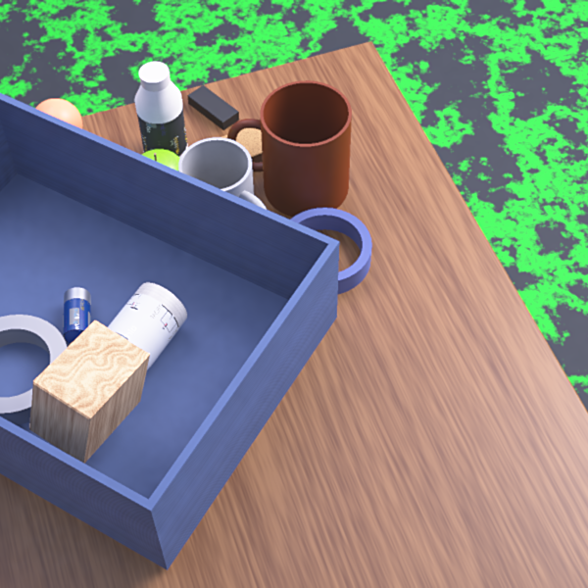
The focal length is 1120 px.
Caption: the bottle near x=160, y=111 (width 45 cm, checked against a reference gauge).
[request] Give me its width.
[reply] 45 cm can't be right. It looks like about 45 mm.
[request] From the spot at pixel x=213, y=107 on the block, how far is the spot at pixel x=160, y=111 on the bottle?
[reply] 117 mm
